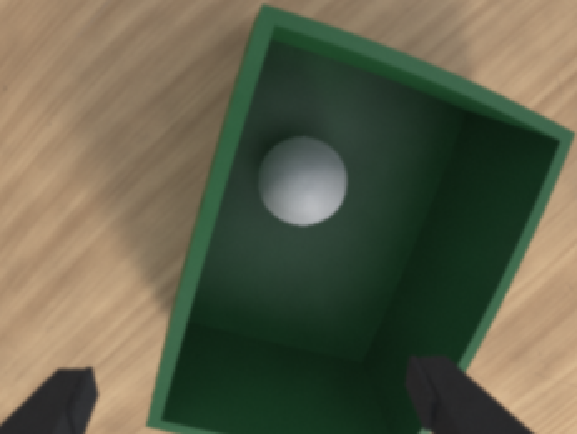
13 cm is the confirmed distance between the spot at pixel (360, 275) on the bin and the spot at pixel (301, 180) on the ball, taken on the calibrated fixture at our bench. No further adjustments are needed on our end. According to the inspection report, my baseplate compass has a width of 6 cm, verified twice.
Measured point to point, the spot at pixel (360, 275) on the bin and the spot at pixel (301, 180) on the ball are 13 cm apart.
